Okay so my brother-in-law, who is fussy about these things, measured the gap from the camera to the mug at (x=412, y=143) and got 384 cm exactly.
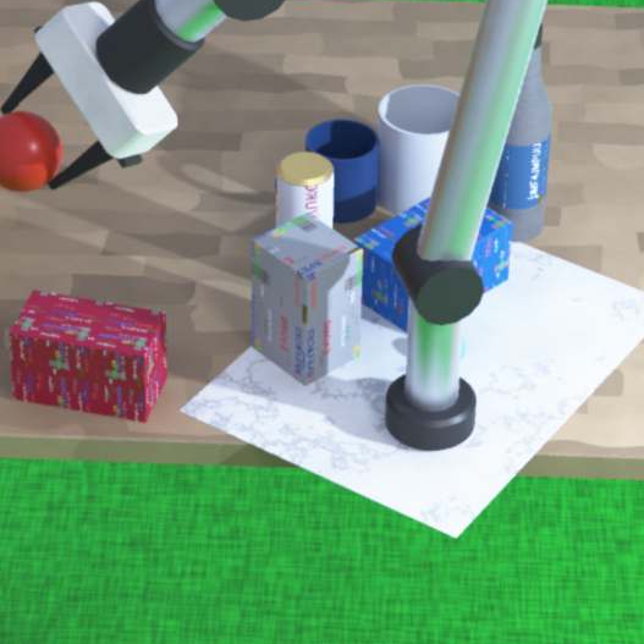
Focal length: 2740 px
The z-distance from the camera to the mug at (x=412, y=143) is 384 cm.
